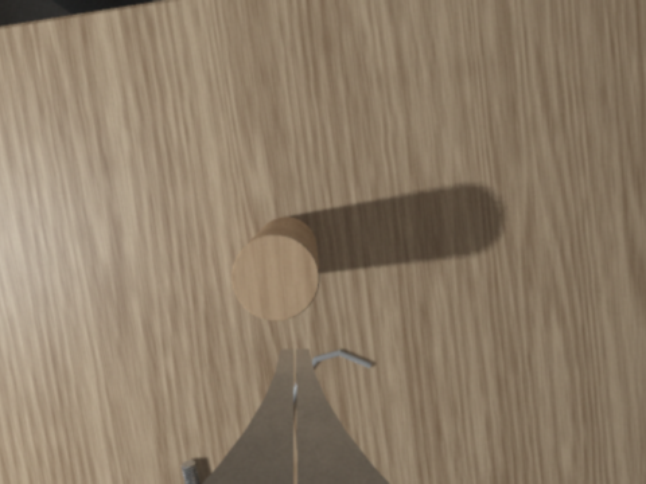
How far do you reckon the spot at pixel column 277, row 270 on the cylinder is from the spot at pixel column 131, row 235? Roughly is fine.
12 centimetres

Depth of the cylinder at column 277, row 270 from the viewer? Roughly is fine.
20 centimetres

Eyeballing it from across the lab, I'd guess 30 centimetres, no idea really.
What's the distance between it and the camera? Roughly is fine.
20 centimetres

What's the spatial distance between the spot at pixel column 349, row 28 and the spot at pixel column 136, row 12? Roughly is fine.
11 centimetres

